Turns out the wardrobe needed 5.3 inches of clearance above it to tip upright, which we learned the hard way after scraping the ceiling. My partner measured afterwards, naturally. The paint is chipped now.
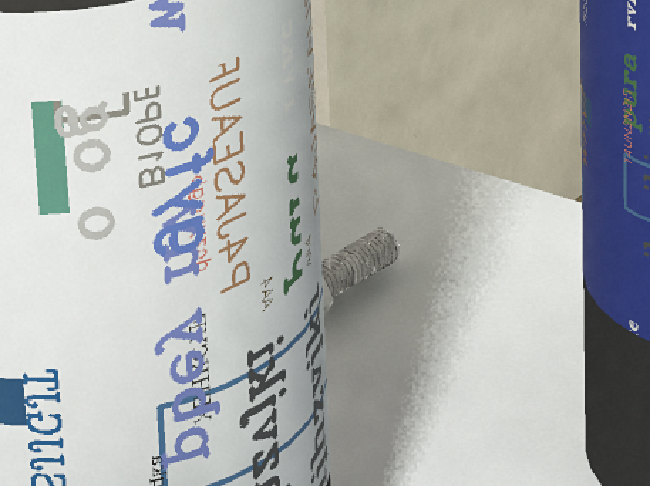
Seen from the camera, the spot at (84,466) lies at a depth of 33.9 inches.
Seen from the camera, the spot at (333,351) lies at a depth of 40.4 inches.
